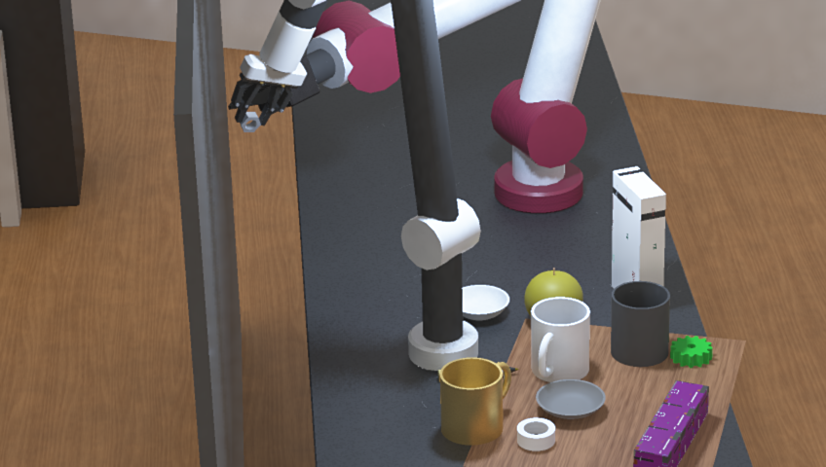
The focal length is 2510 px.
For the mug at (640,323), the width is 8 centimeters.
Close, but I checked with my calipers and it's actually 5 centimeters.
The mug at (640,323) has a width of 5 centimeters.
